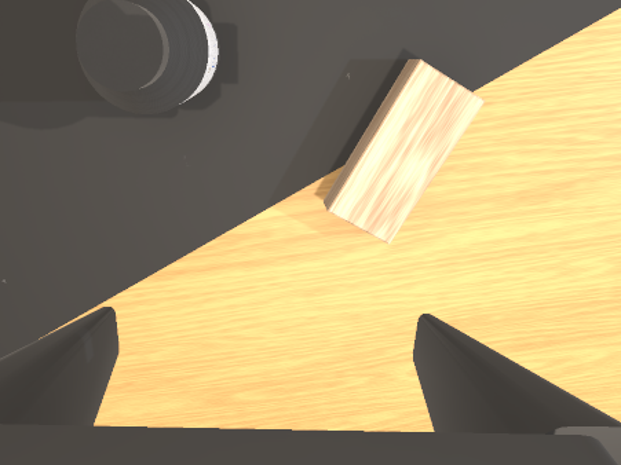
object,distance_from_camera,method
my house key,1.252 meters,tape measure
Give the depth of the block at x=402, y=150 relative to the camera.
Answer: ~0.297 meters
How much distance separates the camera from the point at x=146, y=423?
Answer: ~0.369 meters
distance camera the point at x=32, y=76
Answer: ~0.288 meters
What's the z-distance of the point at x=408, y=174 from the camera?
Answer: ~0.302 meters
